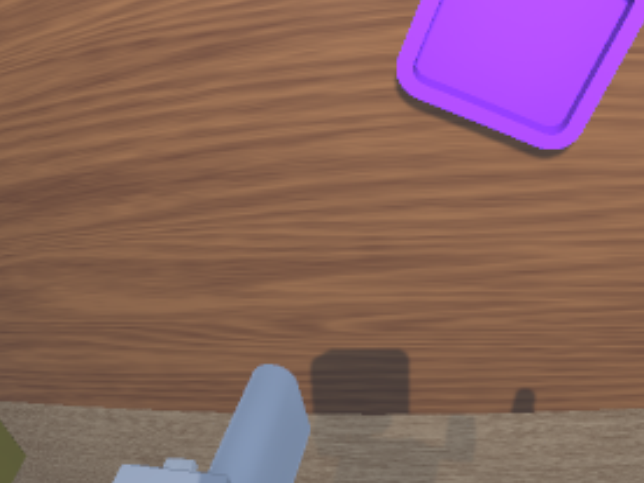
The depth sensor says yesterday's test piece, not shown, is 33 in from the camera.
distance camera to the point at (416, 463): 73 in
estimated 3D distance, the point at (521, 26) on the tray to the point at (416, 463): 70 in
